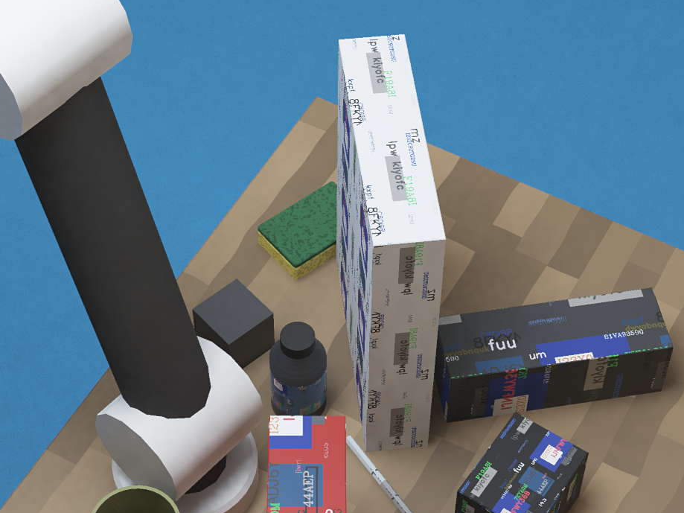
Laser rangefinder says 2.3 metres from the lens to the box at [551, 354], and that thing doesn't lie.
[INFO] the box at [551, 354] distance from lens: 2.3 metres
